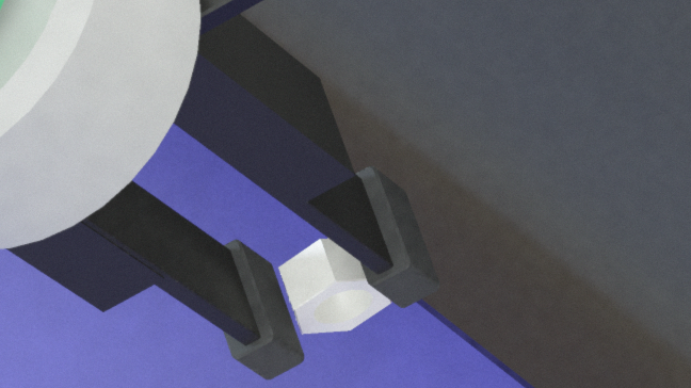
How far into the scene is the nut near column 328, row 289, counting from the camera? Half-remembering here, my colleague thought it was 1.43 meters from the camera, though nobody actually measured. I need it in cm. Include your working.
True size ~ 1.6 cm
Endpoints: (293, 312), (361, 267)
Size in pixels = sqrt((361 - 293)**2 + (312 - 267)**2) = 82 px
Focal length ~ 4870 px
Distance from the camera = focal length * true size / size in pixels = 4870 * 1.6 / 82 = 95.0 cm
